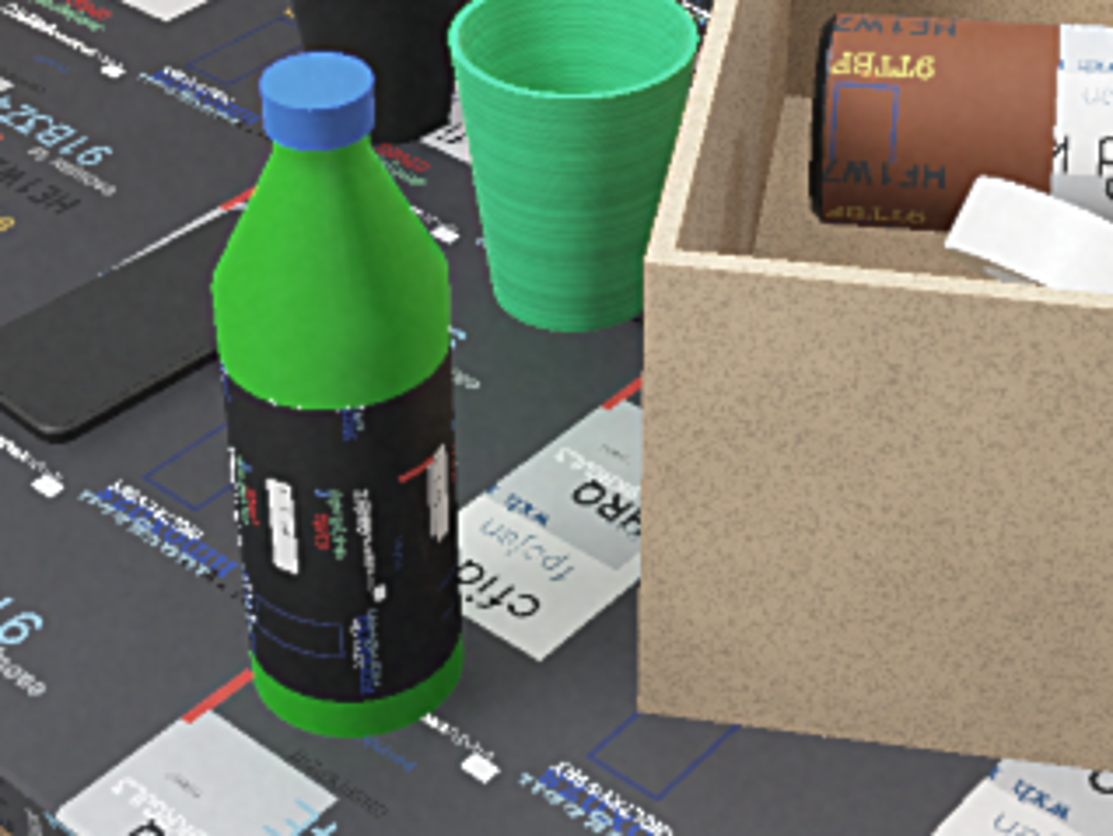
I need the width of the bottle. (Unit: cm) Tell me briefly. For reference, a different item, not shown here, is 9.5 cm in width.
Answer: In reality, the bottle is 6.3 centimeters wide.
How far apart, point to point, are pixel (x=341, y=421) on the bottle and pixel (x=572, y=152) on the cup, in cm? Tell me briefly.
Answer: Straight-line distance, pixel (x=341, y=421) on the bottle to pixel (x=572, y=152) on the cup: 21.1 centimeters.
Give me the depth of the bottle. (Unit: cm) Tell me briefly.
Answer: In camera coordinates, the bottle has a depth of 66.7 centimeters.
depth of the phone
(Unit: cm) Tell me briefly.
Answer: The range from the camera to the phone is 89.1 centimeters.
